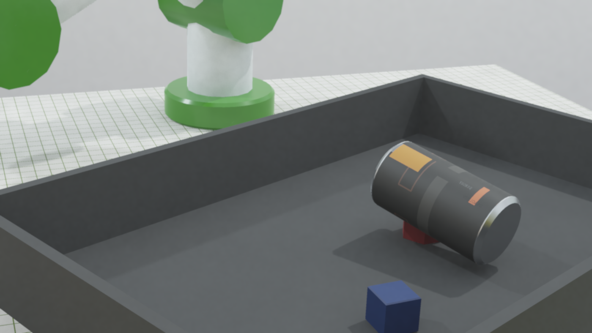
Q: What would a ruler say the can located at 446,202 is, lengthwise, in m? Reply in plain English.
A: close to 0.133 meters
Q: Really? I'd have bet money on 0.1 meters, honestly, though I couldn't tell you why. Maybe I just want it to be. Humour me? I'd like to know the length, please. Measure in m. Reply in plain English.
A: It measures roughly 0.133 meters.
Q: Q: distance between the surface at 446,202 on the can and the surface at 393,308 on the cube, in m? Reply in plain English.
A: approx 0.132 meters
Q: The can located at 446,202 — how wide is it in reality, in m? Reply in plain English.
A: Somewhere near 0.064 meters.
